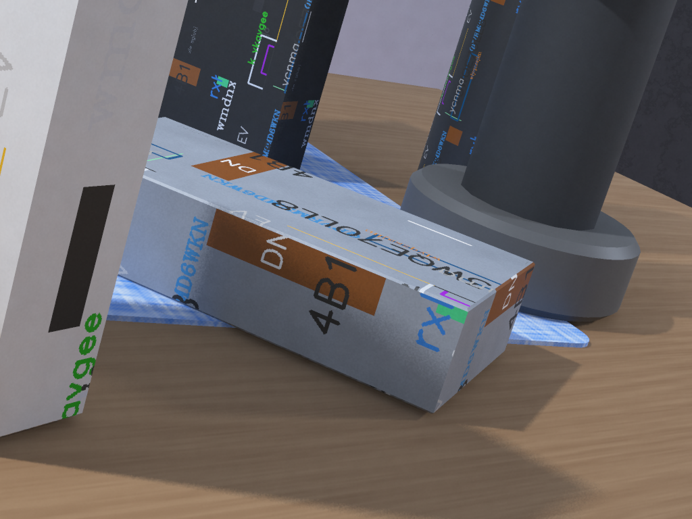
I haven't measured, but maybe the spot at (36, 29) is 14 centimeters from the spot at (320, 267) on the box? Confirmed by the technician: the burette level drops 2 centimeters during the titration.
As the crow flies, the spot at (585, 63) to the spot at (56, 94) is 30 centimeters.
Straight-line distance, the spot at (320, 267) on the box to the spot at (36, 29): 16 centimeters.
